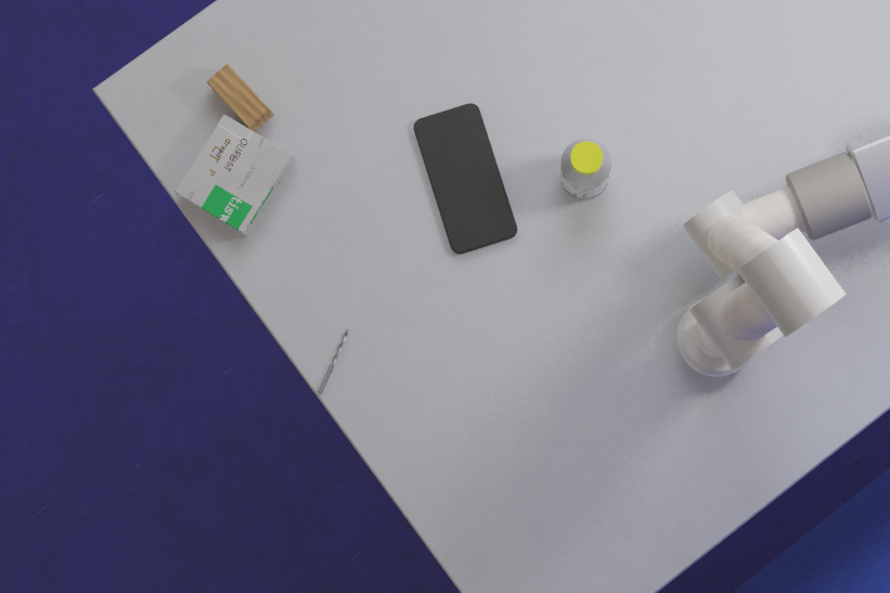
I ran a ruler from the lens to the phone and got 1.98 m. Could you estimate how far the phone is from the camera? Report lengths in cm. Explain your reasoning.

Distance from the camera ≈ 198.0 cm (given)
Answer: 198.0 cm
